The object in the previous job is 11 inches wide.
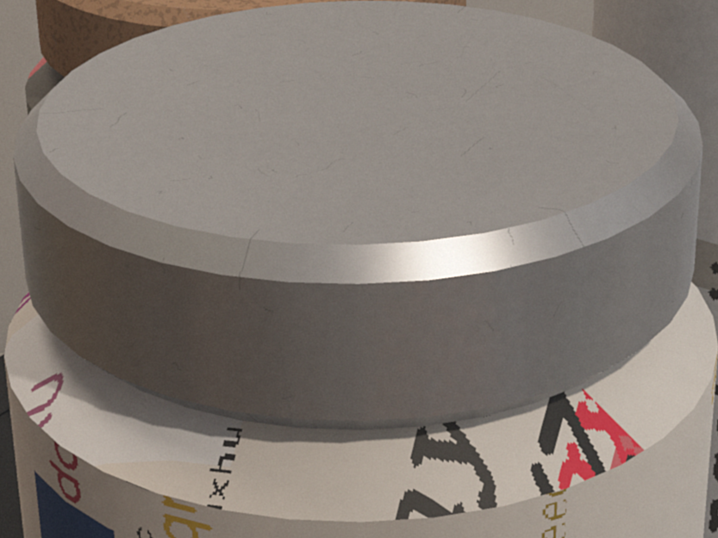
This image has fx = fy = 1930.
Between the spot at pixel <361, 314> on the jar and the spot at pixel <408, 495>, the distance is 0.6 inches.
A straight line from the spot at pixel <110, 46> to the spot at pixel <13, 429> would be 4 inches long.
